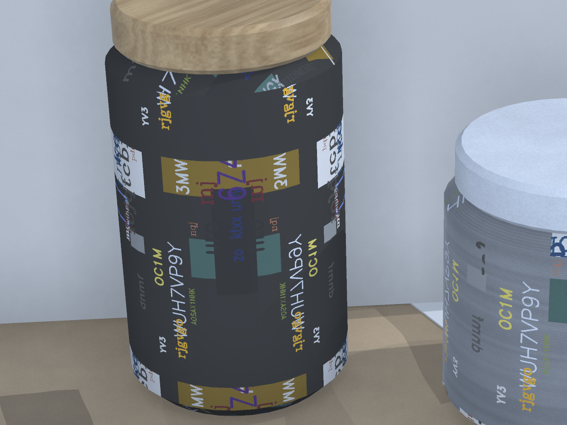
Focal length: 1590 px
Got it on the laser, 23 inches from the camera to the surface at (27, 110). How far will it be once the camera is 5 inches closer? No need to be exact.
That comes to 18 inches.
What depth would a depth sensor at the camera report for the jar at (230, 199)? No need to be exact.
Measured from the camera, the jar at (230, 199) is 20 inches away.
